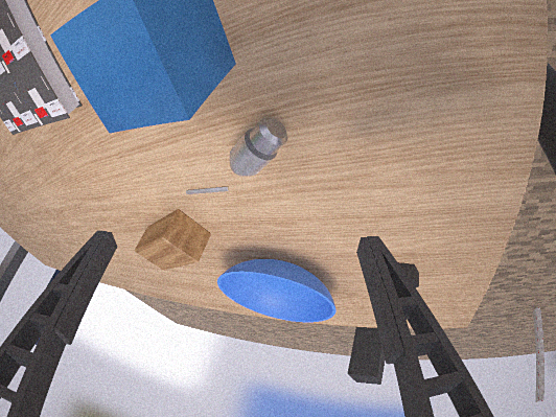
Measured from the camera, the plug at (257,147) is 14 centimetres away.
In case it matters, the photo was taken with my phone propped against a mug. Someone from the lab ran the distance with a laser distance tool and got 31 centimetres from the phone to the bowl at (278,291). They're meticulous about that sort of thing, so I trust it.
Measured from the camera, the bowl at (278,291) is 31 centimetres away.
